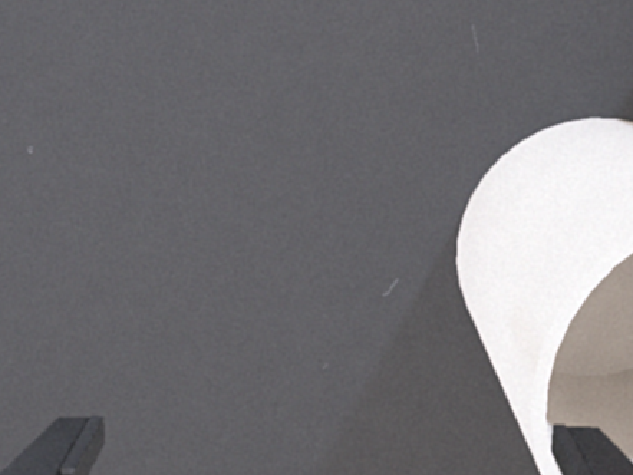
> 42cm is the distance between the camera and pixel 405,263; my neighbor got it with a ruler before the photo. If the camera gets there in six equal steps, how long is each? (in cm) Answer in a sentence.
That would be 7 cm.
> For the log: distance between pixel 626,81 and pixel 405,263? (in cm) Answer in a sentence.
Measured in 3D, the distance from pixel 626,81 to pixel 405,263 is 12.7 cm.
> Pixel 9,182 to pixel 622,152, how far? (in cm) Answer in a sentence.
Measured point to point, pixel 9,182 and pixel 622,152 are 26.3 cm apart.
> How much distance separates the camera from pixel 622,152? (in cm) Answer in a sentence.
Relative to the camera, pixel 622,152 sits at a depth of 32.4 cm.
